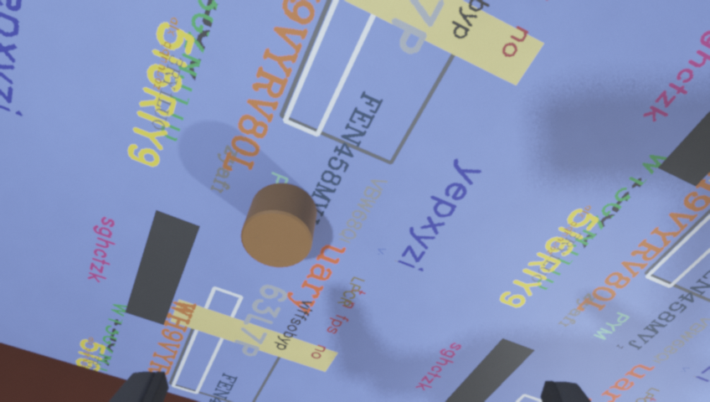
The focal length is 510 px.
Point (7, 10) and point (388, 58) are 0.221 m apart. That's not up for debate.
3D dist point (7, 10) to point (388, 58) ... 0.221 m
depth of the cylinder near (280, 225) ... 0.323 m
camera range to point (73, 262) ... 0.392 m
